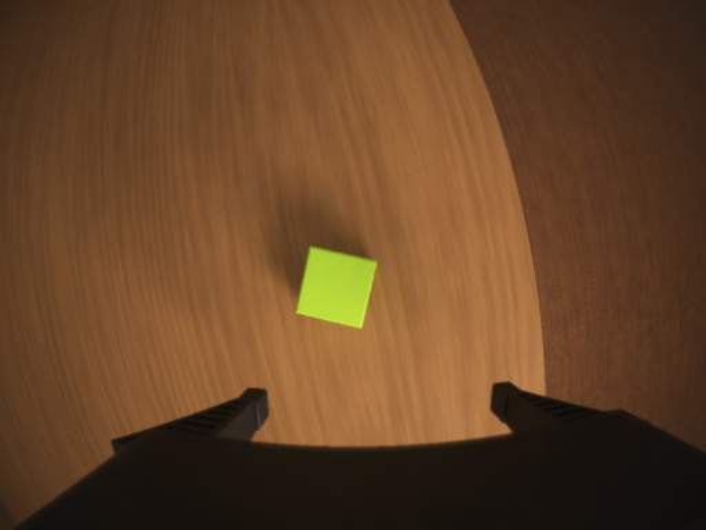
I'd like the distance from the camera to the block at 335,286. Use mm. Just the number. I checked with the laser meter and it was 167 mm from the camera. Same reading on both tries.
167
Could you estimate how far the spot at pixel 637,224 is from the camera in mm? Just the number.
807
